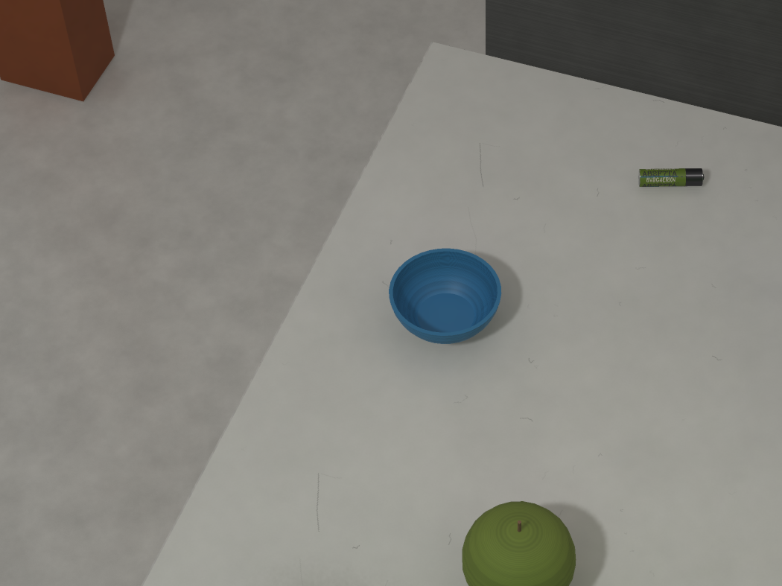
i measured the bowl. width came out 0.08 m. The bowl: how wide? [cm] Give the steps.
True span = 8.0 cm (from the question)
No estimate is needed, so the answer is 8.0 cm.
